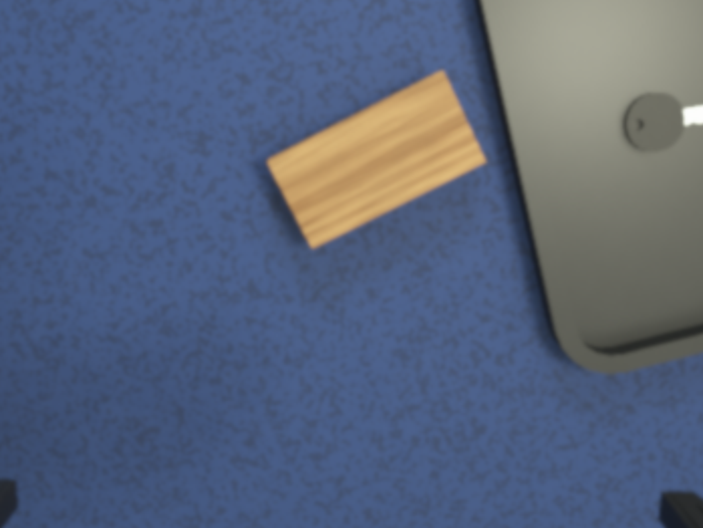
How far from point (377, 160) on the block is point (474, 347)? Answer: The Euclidean distance from point (377, 160) on the block to point (474, 347) measures 9 cm.
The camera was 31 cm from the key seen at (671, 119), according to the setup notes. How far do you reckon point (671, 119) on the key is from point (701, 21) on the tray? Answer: A string stretched from point (671, 119) on the key to point (701, 21) on the tray would measure 3.8 cm.
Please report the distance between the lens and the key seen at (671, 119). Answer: The key seen at (671, 119) sits 31 cm from the camera.
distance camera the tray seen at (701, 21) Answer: The tray seen at (701, 21) has a depth from the camera of 30.6 cm.
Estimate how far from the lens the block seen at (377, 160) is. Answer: Measured from the camera, the block seen at (377, 160) is 29.7 cm away.
